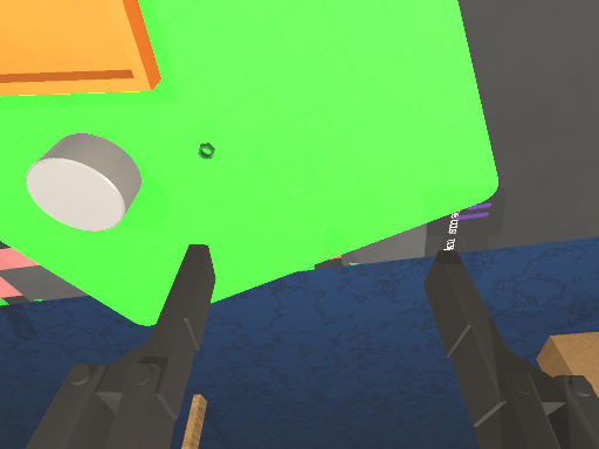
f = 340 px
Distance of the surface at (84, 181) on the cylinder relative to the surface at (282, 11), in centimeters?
15.1 cm
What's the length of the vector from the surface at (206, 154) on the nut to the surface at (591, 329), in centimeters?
202.2 cm
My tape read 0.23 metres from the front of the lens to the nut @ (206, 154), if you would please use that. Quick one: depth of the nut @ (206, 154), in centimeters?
23 cm
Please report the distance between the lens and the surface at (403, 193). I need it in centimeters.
25.3 cm
